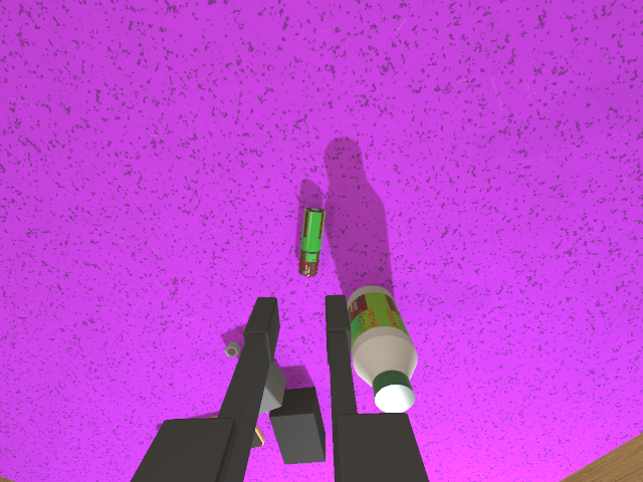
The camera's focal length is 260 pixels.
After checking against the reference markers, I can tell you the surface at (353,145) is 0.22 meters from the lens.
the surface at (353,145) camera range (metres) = 0.22
